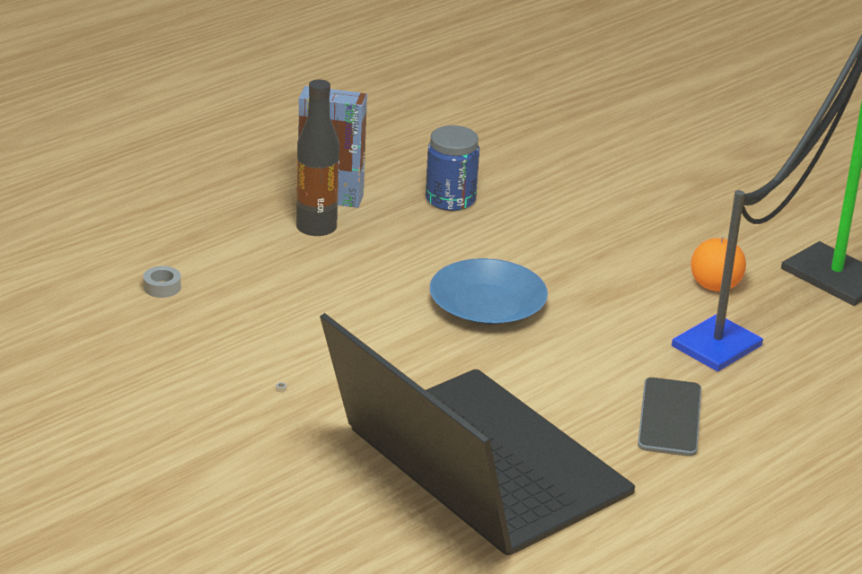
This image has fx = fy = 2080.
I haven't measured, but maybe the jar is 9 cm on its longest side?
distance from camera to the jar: 303 cm.
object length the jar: 12 cm.
